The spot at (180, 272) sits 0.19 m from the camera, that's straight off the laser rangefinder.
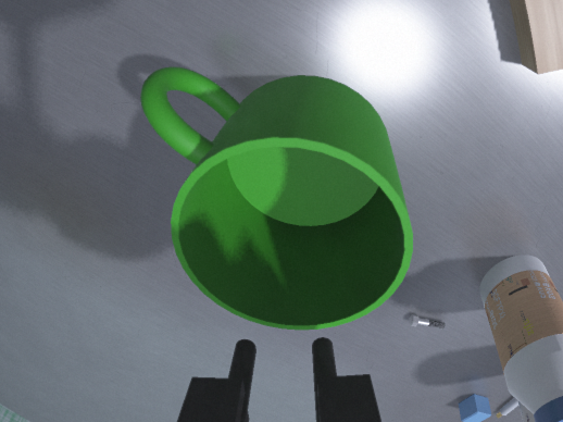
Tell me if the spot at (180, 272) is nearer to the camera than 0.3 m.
Yes.
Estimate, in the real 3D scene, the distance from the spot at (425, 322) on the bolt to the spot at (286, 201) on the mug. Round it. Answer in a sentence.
It comes to 0.1 m.
